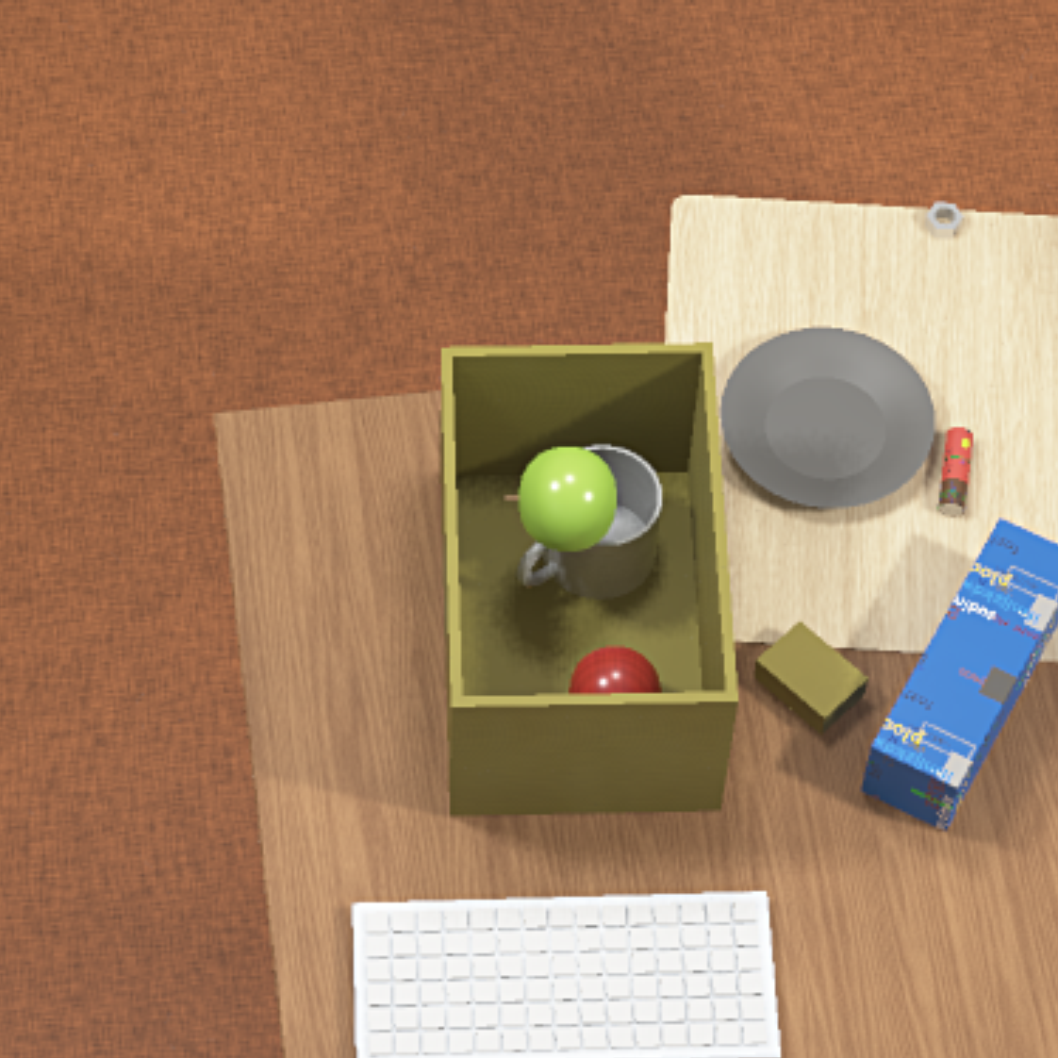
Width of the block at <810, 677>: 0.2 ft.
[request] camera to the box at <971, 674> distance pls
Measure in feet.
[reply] The camera is separated from the box at <971, 674> by 9.9 ft.
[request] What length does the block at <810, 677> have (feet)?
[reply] Along its longest axis, the block at <810, 677> measures 0.3 ft.
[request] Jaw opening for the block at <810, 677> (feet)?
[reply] Width-wise, the block at <810, 677> comes in at 0.2 ft.
